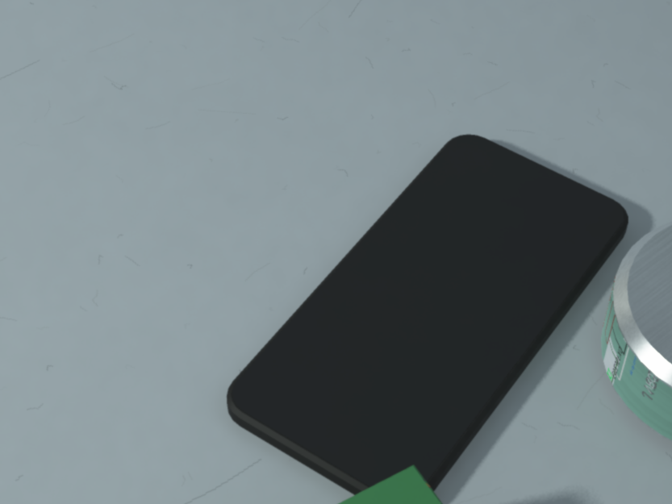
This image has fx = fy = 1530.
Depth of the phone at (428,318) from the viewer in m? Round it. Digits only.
0.54

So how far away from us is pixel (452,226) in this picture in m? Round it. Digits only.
0.56

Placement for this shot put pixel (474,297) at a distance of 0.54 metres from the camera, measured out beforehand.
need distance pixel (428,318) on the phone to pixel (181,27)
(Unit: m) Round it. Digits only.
0.19

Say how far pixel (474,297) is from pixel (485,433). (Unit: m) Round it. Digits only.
0.05

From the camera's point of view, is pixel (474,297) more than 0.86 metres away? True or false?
false

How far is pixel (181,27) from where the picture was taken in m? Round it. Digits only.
0.64

